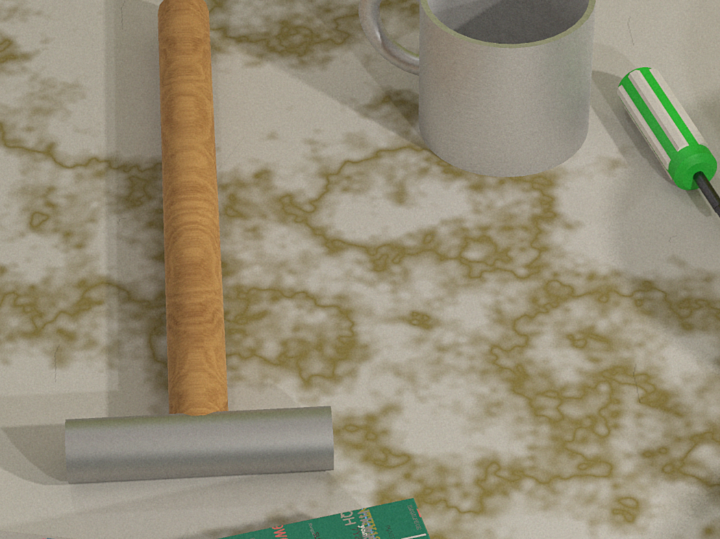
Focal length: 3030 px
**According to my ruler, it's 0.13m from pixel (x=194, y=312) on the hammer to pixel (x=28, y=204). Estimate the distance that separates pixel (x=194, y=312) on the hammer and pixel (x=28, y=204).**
0.13m

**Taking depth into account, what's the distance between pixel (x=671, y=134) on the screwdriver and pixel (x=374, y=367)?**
I get 0.19m.

